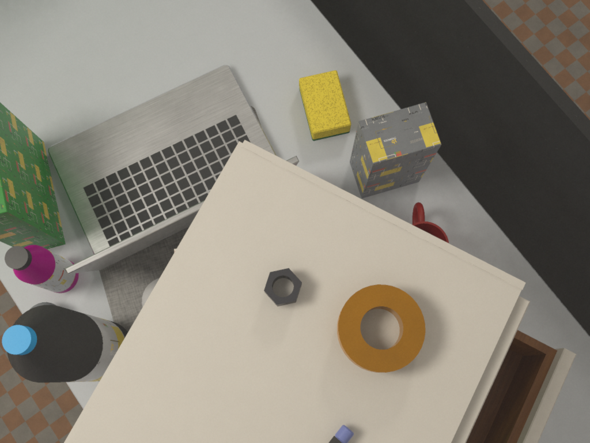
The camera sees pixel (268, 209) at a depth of 540 millimetres.
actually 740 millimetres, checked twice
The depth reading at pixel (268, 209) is 740 millimetres.
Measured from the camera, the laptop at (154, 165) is 1432 millimetres away.
